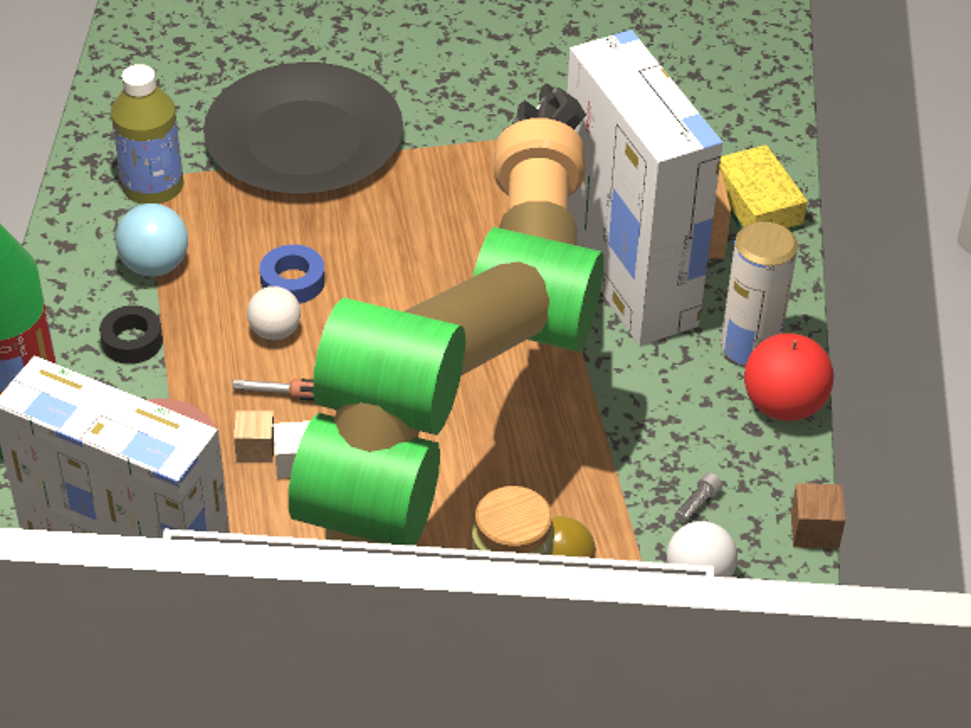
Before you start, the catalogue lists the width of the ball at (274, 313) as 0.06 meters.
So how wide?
0.06 meters

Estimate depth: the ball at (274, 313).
2.45 meters

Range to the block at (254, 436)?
2.35 meters

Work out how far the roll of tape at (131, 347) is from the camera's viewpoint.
2.46 meters

